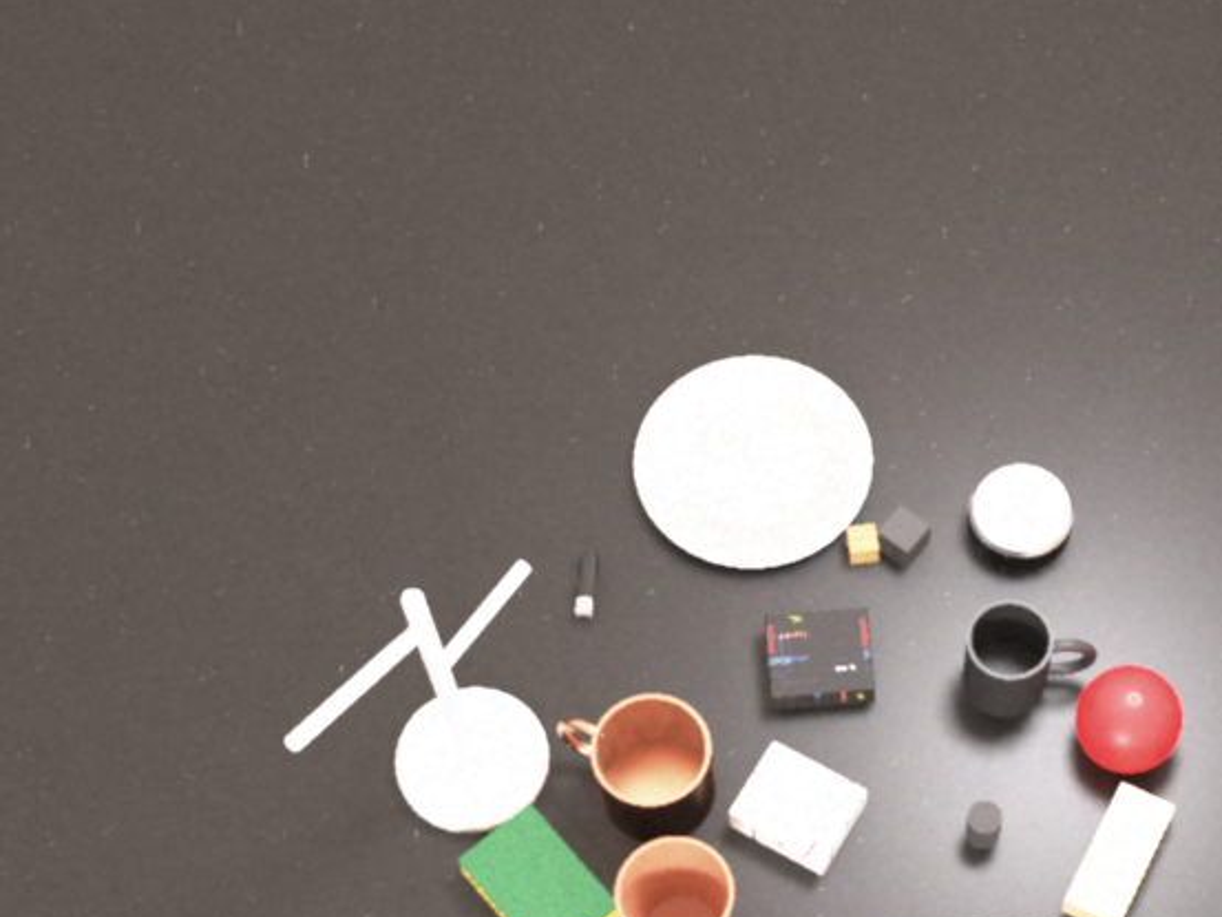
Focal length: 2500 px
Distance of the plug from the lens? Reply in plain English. In camera coordinates, the plug has a depth of 2.02 meters.
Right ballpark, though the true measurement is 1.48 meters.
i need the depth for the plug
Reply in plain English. The scene depth at the plug is 1.48 meters.
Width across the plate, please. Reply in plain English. Edge to edge, the plate spans 0.14 meters.
